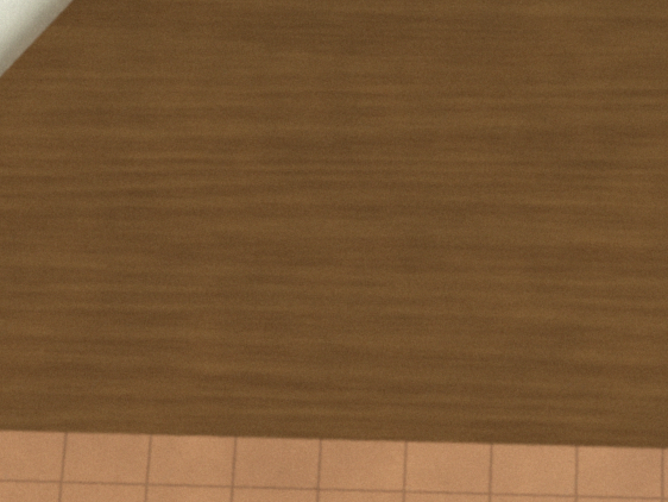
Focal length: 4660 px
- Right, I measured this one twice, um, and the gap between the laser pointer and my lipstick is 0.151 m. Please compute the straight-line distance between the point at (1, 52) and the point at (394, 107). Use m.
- approximately 1.46 m
